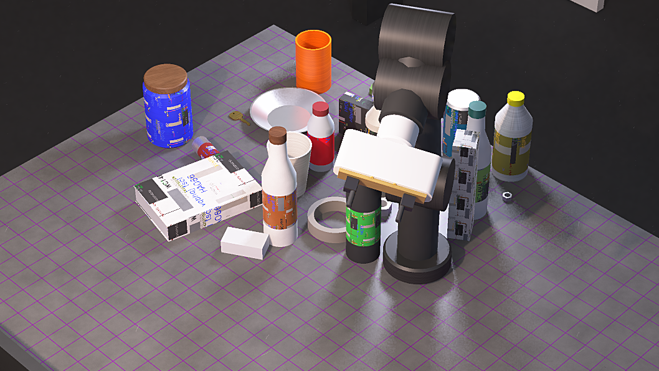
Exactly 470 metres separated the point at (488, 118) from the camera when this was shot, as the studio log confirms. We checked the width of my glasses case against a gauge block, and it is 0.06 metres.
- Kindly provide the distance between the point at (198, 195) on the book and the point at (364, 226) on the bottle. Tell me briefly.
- It's about 0.33 metres.
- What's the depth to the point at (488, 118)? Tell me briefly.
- It looks closer to 4.09 metres, so I'd double-check that 470 metres.
